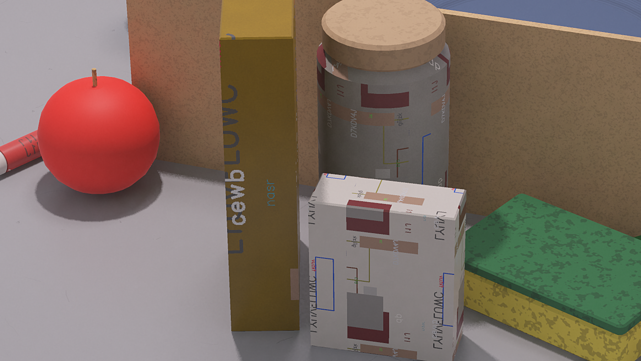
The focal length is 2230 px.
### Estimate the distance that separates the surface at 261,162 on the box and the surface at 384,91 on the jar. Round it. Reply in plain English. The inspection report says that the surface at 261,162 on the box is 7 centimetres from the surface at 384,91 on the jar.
I get 7 centimetres.

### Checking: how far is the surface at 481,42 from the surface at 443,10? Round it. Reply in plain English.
It comes to 2 centimetres.

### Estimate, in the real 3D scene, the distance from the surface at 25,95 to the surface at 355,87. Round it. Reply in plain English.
Straight line: 27 centimetres.

